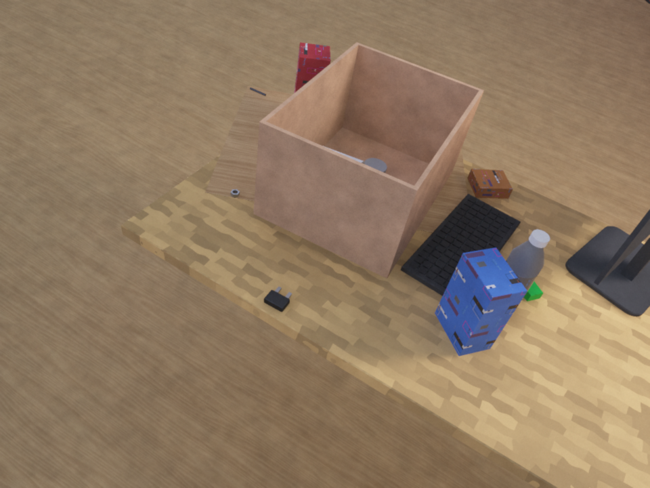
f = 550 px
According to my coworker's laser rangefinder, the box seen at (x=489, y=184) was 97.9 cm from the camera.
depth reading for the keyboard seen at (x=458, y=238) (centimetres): 88.1
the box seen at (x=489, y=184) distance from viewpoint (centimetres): 97.9
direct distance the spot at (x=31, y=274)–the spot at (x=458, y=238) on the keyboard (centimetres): 107.4
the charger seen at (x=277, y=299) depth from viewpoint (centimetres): 74.8
